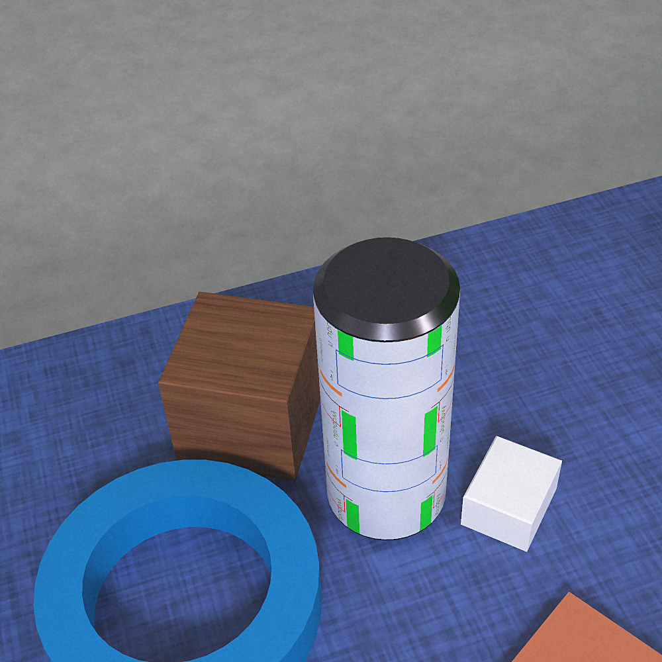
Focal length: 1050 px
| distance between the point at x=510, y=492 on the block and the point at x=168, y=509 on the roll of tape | 14.7 centimetres |
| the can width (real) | 5.1 centimetres |
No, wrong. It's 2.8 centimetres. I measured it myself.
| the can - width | 2.8 centimetres |
